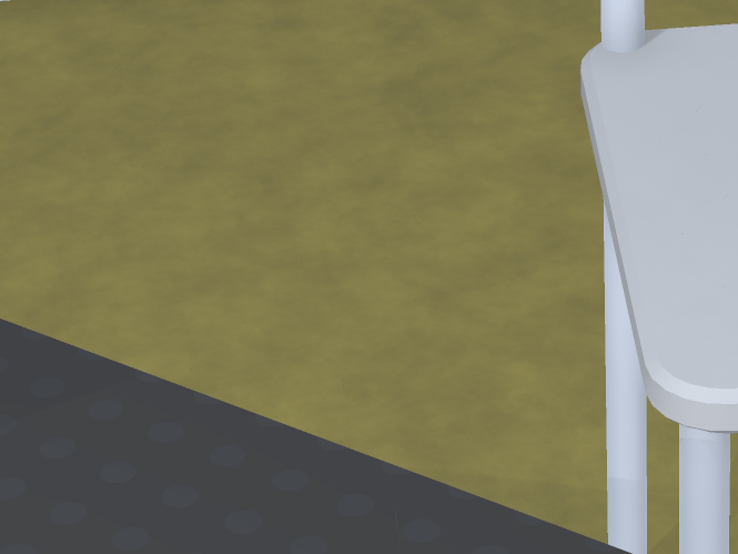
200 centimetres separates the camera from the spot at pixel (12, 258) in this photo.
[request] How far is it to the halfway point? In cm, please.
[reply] 100
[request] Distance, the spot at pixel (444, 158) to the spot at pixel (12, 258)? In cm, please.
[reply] 30
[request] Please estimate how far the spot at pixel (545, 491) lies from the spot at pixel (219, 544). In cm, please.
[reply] 107.7
